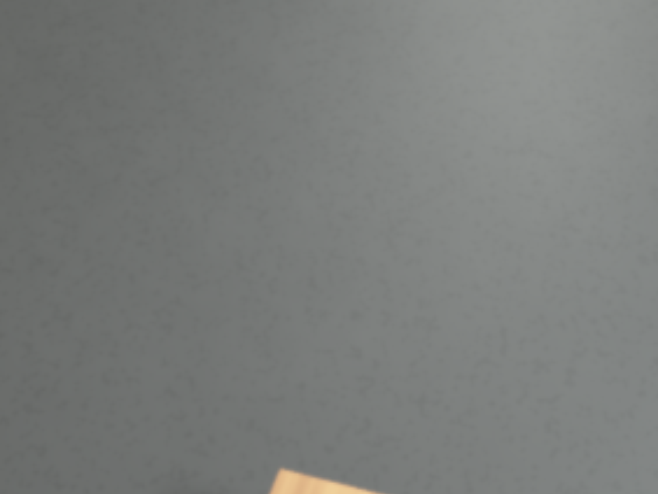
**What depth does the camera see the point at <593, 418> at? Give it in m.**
0.268m

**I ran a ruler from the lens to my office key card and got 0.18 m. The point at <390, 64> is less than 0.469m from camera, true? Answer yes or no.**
yes

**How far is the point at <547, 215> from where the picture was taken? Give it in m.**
0.316m

